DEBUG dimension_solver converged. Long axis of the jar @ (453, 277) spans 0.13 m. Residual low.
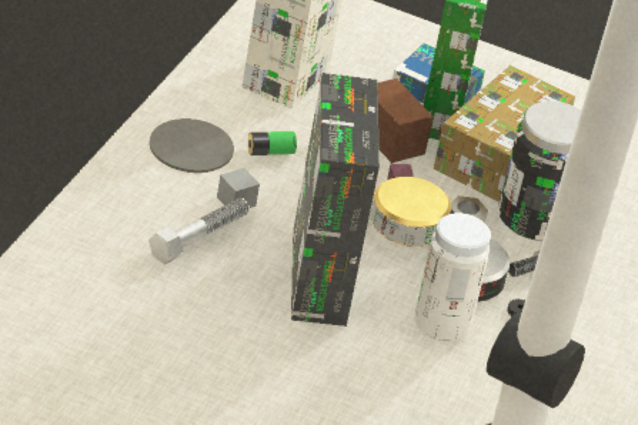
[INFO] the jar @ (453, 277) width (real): 0.06 m
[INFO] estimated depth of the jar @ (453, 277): 2.44 m
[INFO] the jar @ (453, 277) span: 0.13 m
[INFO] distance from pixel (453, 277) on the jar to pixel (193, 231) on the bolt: 0.28 m
